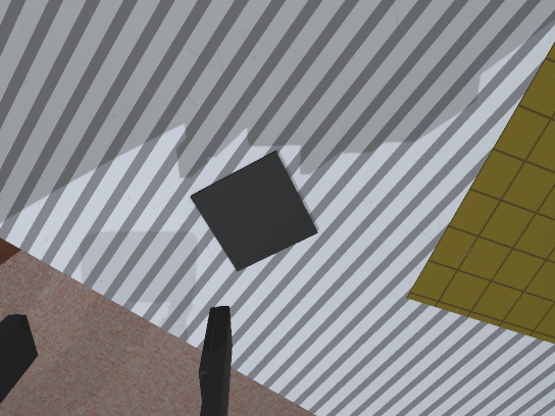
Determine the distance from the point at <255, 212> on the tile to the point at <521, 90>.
17.2 centimeters
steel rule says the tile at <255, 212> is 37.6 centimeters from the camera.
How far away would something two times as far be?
75.2 centimeters
